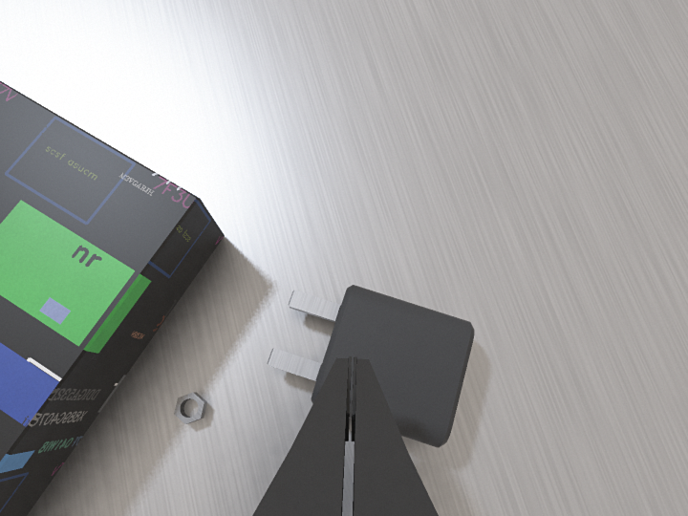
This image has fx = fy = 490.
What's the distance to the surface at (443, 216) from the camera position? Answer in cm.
20.1cm or so.
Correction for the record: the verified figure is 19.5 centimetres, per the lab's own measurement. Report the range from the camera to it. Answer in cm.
It's 19.5cm away.
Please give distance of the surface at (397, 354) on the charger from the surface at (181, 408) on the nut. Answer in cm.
7.8cm
